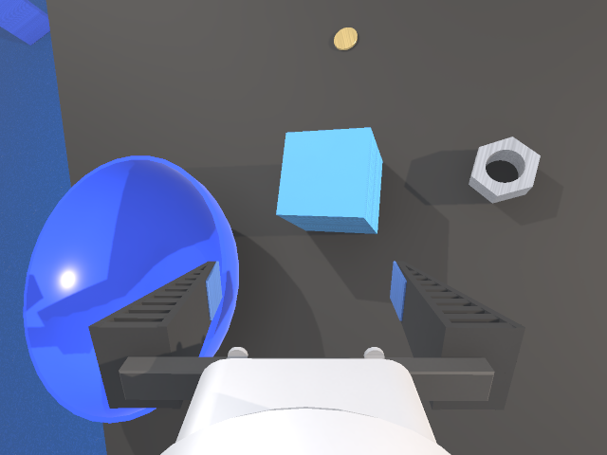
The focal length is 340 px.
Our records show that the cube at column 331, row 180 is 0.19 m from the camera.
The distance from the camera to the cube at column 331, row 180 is 0.19 m.
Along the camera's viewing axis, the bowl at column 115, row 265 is 0.28 m out.
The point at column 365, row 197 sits 0.18 m from the camera.
